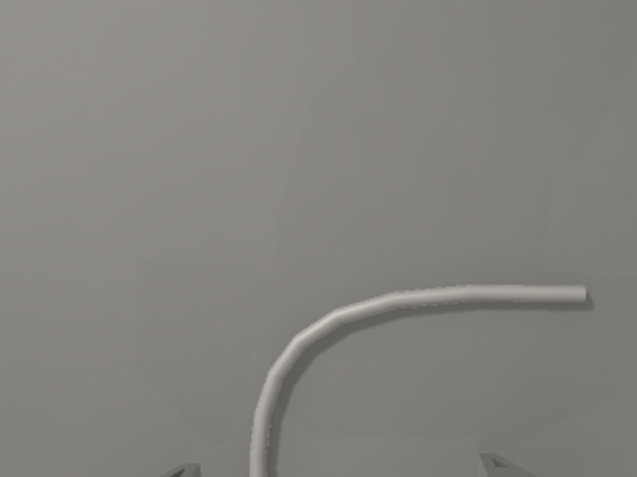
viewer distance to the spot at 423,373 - 6 inches
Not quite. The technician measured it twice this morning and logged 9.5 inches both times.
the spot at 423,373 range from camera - 9.5 inches
